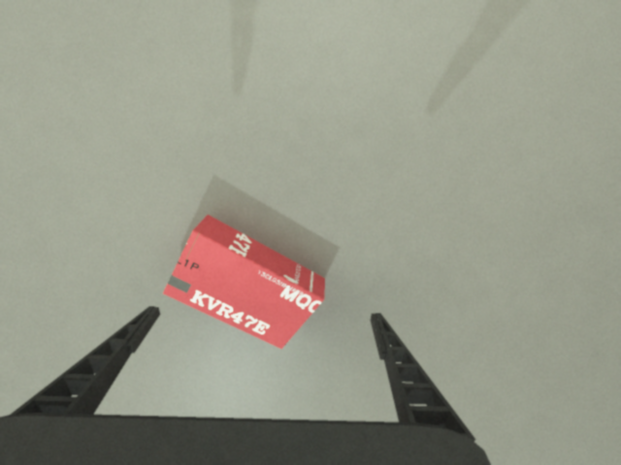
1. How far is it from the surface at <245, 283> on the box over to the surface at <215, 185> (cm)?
7.4
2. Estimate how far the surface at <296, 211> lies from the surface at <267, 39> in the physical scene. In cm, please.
10.7
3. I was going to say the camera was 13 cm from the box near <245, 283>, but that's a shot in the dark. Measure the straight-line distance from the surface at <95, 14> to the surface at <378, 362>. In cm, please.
33.6
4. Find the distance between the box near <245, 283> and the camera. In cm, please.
20.9
